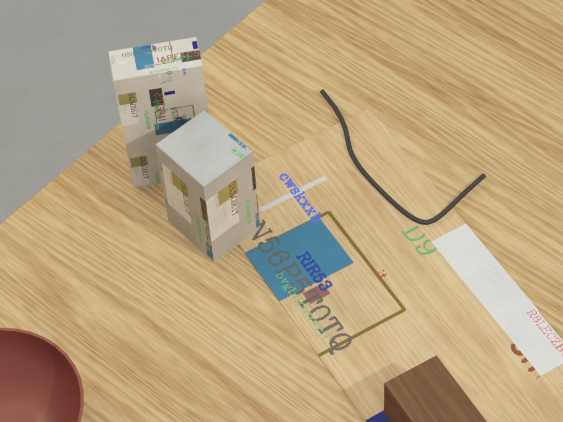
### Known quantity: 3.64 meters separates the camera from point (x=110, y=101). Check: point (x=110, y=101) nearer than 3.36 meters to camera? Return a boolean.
false

